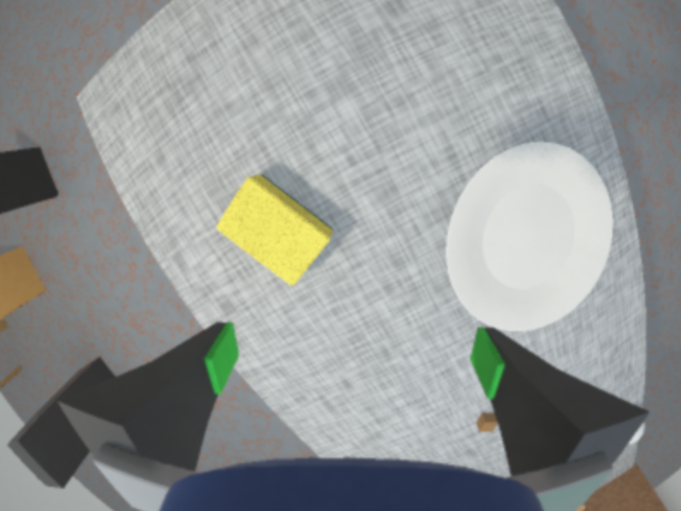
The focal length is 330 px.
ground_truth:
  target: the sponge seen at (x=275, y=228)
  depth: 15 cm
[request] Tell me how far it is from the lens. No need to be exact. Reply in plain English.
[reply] The depth is 15 cm.
